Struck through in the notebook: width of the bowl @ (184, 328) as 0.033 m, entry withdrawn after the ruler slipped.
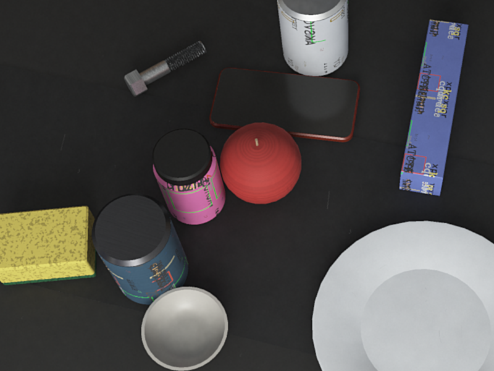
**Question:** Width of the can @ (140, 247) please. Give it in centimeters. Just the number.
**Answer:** 7.1

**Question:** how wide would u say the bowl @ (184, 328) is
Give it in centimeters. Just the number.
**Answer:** 8.3

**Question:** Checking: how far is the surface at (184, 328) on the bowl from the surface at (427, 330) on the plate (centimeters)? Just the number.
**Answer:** 23.8

